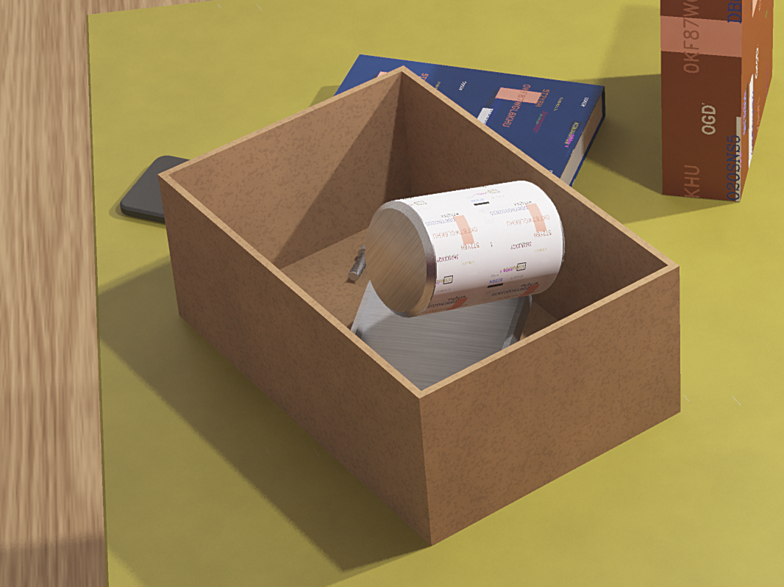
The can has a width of 0.07 meters.
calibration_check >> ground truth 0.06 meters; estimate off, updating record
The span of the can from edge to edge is 0.06 meters.
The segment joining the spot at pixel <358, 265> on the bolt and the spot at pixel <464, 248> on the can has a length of 0.18 meters.
